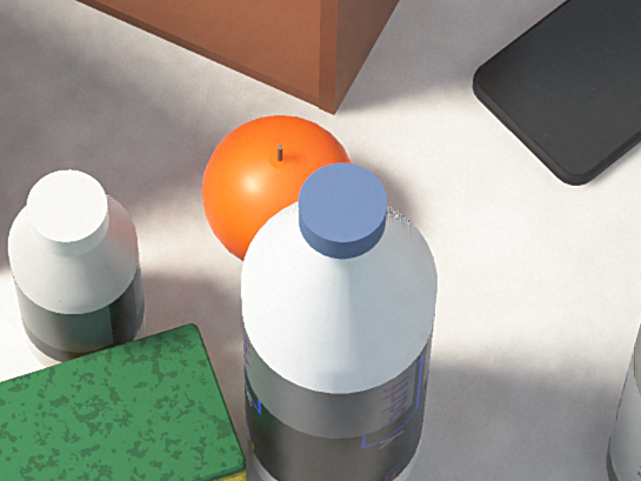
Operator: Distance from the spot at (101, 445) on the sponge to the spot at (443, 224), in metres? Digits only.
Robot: 0.18
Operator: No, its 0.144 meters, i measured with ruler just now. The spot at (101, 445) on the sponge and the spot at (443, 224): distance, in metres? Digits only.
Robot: 0.144
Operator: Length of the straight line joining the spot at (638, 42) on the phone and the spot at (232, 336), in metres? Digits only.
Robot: 0.174
